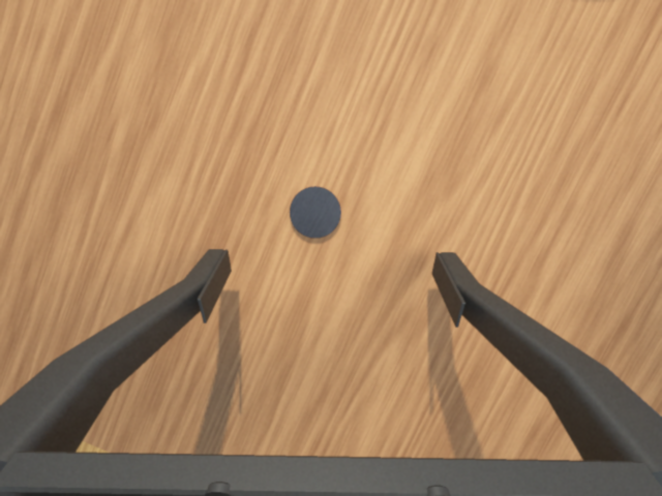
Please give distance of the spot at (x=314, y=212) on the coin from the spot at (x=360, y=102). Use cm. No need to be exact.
5 centimetres
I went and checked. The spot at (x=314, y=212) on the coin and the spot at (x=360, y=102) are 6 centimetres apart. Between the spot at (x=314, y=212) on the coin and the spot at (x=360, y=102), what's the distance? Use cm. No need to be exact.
6 centimetres
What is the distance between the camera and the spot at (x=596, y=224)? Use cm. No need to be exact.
17 centimetres
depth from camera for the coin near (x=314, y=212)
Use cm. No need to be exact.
17 centimetres
